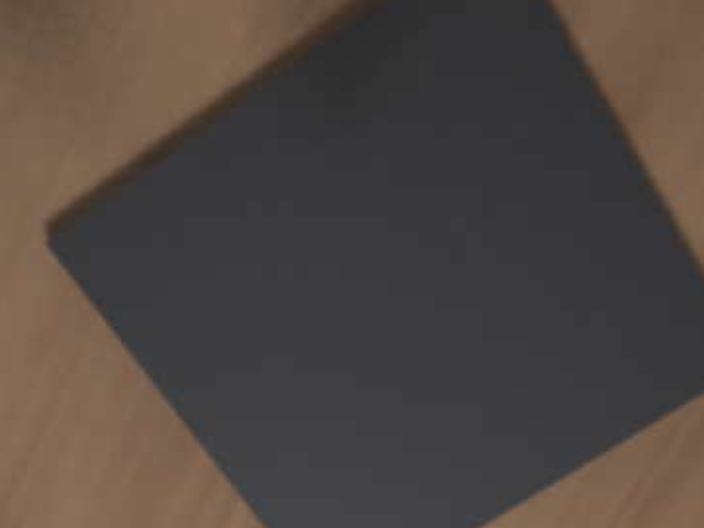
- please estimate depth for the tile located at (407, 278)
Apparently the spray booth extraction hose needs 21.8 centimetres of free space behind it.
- 15.6 centimetres
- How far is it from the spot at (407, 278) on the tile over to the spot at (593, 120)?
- 4.1 centimetres
